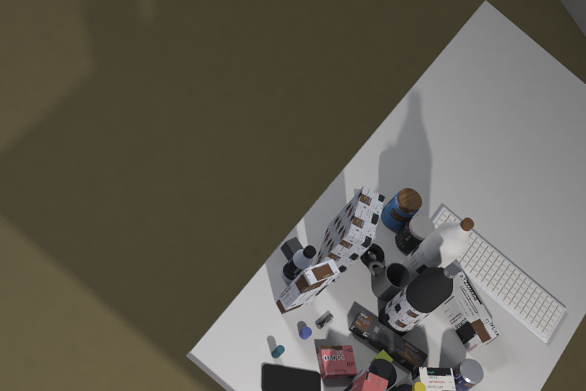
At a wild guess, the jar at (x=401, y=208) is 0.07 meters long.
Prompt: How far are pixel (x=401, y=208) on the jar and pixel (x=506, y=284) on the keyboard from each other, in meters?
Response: Estimated: 0.37 meters.

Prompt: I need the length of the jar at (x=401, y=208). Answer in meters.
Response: It's 0.12 meters long.

